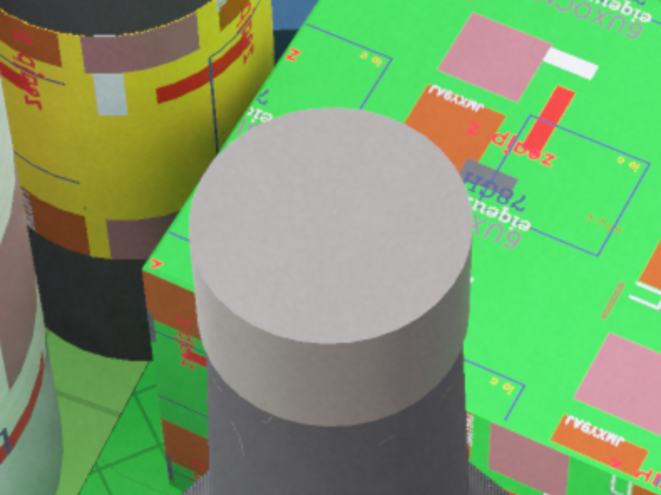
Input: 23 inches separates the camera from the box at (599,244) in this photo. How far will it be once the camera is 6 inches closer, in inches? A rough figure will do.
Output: That would be 17 inches.
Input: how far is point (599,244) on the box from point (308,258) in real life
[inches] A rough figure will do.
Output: I get 10 inches.
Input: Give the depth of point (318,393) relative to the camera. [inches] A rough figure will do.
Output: 13 inches.
